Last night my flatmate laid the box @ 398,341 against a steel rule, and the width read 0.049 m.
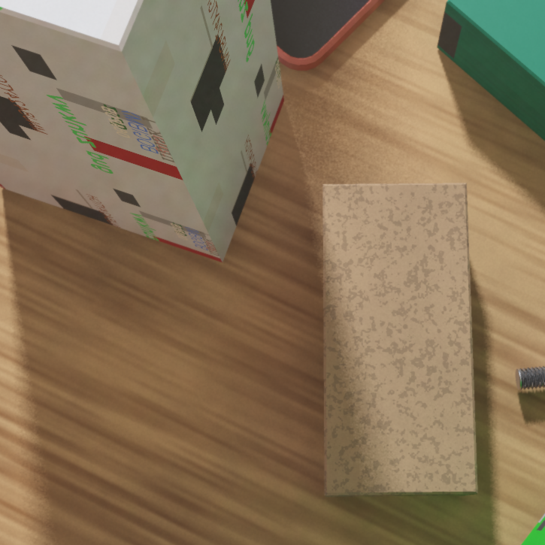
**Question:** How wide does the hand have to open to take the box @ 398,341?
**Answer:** 0.049 m.

